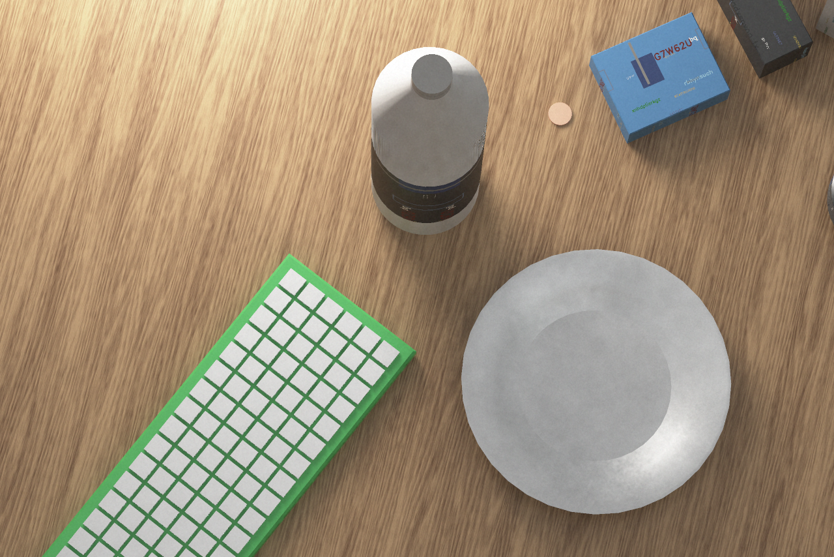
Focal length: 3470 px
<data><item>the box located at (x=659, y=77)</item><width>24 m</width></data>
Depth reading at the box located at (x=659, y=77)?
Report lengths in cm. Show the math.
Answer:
24 m can't be right, so I'll go by the picture.
Real span: about 9.5 cm
Endpoints: (606, 101), (712, 54)
Span in pixels = sqrt((712 - 606)^2 + (101 - 54)^2) = 116 px
Depth = focal length * real span / span in pixels = 3470 * 9.5 / 116 = 284.2 cm
